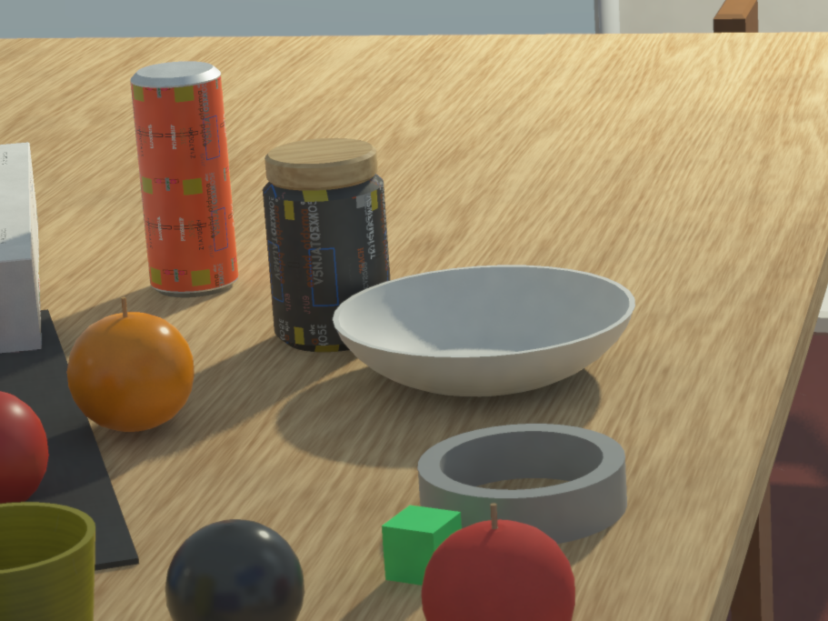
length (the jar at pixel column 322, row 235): 11.9cm.
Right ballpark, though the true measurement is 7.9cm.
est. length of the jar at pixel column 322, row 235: 7.9cm.
